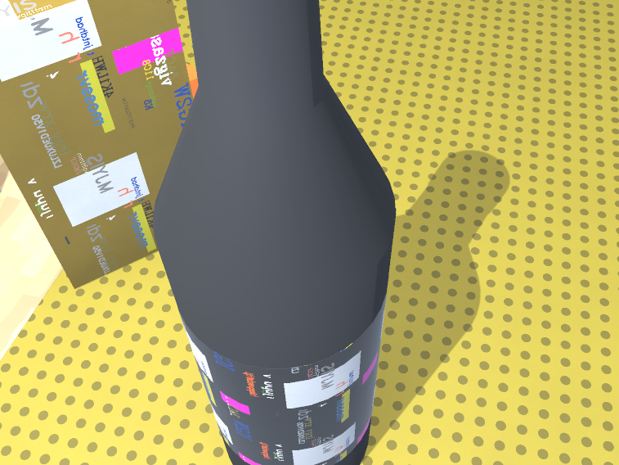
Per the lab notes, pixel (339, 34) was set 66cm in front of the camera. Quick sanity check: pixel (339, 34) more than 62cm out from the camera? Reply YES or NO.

YES.

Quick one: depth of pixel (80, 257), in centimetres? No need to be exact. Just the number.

48

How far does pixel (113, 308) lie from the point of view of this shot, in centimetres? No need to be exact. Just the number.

49

